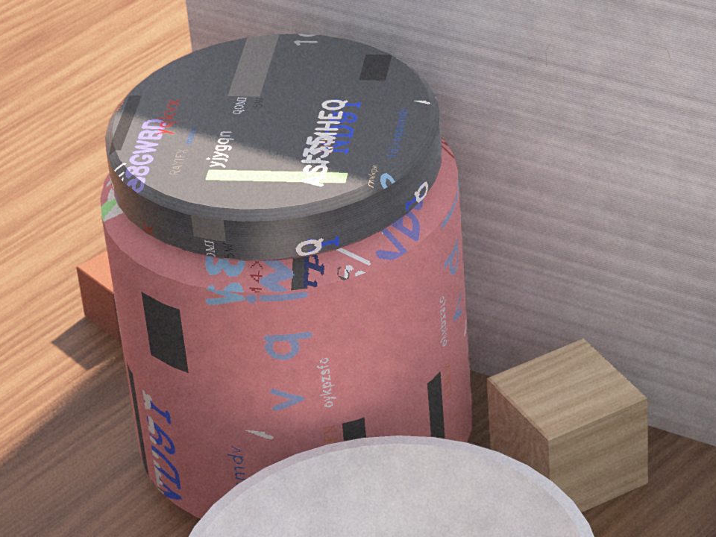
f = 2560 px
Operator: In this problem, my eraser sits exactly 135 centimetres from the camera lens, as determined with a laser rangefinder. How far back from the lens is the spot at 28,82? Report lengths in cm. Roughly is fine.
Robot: 84 centimetres.
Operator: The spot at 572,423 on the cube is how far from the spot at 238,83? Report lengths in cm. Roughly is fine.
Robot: 12 centimetres.
